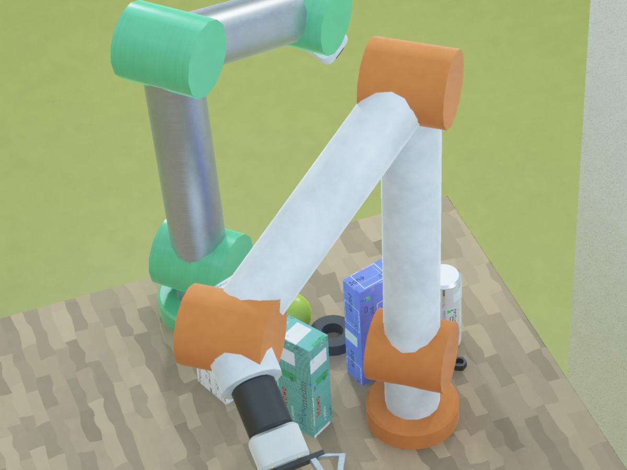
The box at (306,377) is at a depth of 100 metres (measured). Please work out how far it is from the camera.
It looks closer to 2.76 metres, so I'd double-check that 100 metres.
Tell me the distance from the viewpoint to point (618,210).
about 3.19 metres
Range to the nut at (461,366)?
about 2.91 metres
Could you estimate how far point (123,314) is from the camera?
about 3.04 metres
